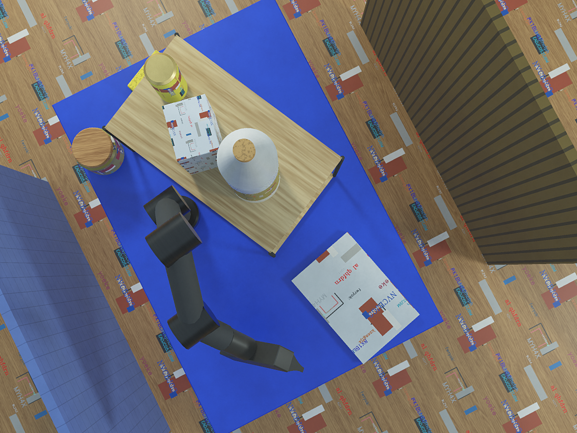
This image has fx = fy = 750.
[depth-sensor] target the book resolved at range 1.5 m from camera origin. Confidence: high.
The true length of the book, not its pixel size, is 0.22 m.
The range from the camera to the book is 1.5 m.
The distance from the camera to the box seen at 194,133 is 1.13 m.
